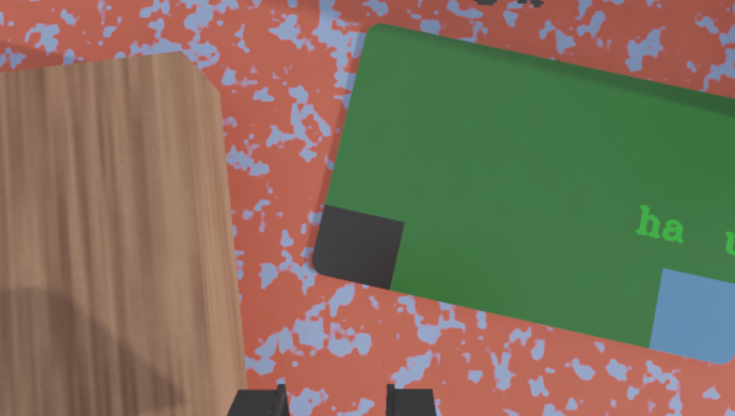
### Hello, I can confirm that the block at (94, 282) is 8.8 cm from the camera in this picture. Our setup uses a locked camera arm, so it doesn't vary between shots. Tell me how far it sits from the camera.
8.8 cm

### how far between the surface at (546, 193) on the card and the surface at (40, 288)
7 cm

